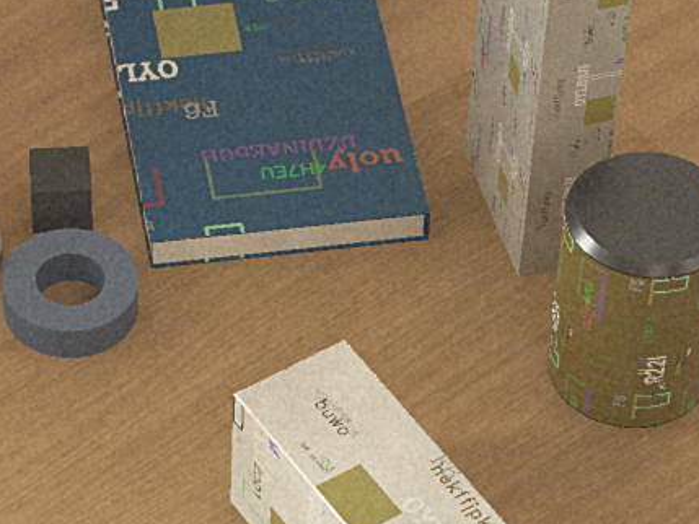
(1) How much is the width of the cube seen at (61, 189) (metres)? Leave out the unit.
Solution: 0.03
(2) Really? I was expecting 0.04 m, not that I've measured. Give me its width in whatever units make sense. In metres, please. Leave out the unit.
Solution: 0.03
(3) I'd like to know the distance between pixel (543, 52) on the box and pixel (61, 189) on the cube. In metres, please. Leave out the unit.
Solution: 0.25
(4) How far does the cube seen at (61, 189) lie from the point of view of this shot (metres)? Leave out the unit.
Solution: 1.86
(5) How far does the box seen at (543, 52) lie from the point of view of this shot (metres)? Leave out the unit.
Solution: 1.75
